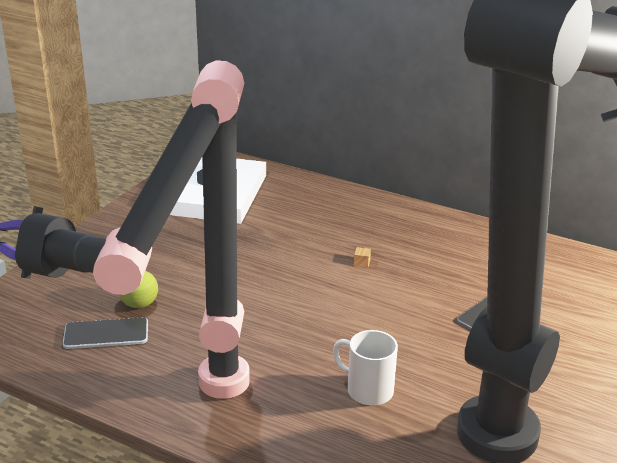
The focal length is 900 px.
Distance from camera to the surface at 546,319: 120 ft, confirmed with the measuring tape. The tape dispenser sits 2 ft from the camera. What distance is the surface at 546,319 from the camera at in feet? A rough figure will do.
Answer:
That 120 ft doesn't fit this picture. I'd estimate 6 ft.
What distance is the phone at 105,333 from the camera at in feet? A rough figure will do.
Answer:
5 ft
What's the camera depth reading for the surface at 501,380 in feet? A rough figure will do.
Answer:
5 ft
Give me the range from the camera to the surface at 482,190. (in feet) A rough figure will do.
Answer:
7 ft
